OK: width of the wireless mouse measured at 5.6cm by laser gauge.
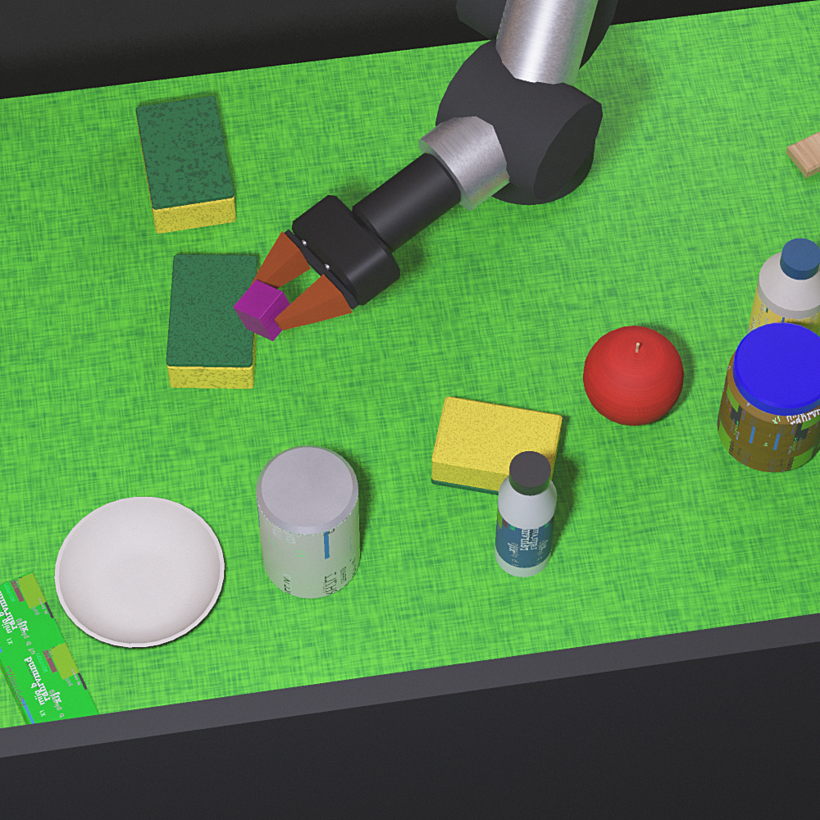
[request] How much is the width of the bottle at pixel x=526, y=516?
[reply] 4cm
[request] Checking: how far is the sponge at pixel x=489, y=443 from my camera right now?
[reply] 202cm
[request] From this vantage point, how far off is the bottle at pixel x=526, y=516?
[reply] 193cm
